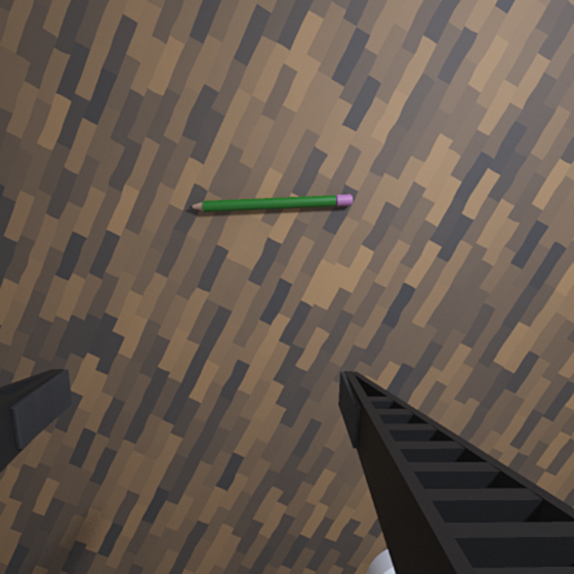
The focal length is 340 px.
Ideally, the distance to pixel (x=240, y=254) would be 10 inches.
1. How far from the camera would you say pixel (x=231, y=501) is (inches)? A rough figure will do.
12 inches or so.
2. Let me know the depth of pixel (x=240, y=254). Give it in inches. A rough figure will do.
Around 11 inches.
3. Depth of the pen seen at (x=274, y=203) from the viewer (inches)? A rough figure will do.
The camera is 10 inches from the pen seen at (x=274, y=203).
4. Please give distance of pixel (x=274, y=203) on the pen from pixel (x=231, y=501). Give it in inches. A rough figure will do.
Just about 10 inches.
